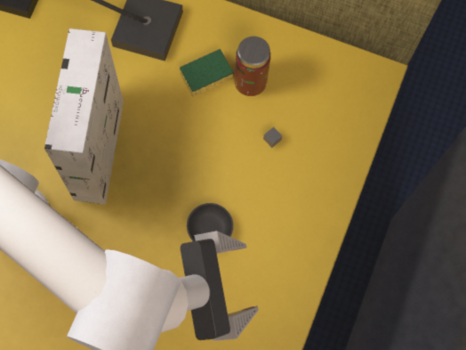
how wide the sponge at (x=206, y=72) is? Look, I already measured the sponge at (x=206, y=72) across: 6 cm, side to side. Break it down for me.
Physical span ≈ 6.0 cm (your figure)
Answer: 6.0 cm
